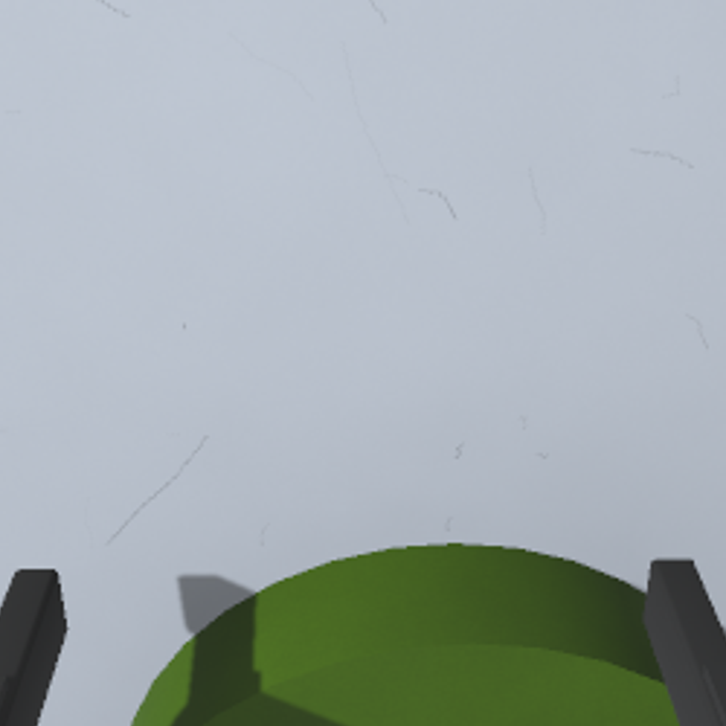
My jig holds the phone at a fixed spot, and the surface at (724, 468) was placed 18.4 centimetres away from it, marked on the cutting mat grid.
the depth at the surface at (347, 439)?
17.9 centimetres

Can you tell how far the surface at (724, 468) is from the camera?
18.4 centimetres

